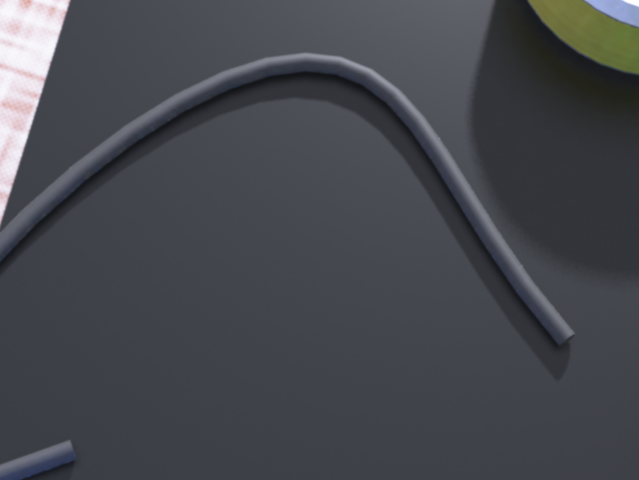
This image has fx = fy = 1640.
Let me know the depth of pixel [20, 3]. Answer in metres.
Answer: 0.494 m from the camera.
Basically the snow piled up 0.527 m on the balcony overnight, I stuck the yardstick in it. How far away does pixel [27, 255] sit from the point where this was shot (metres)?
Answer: 0.462 m or so.
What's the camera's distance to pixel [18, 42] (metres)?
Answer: Roughly 0.489 m.
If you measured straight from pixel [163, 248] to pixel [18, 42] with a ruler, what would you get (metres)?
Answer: roughly 0.08 m
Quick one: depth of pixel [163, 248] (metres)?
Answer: I'd say 0.465 m.
